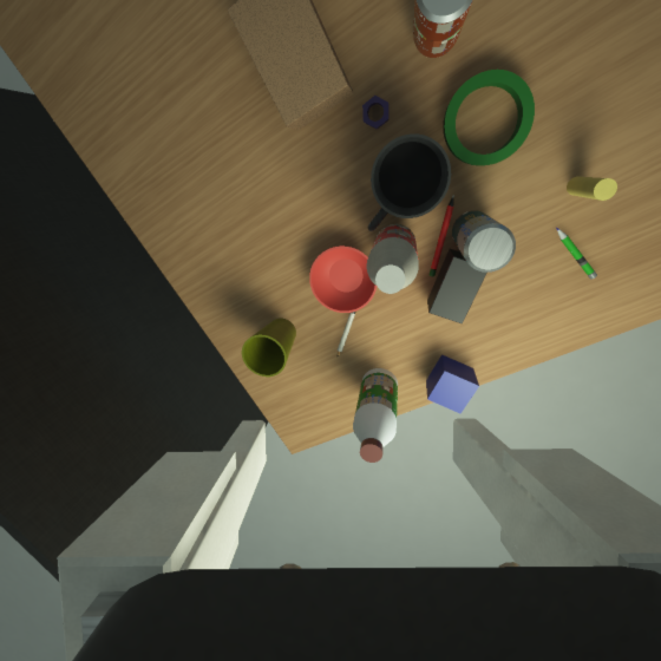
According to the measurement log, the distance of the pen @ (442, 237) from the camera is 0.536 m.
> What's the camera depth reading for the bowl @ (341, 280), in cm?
Approximately 59.1 centimetres.
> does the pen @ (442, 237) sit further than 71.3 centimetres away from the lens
No.
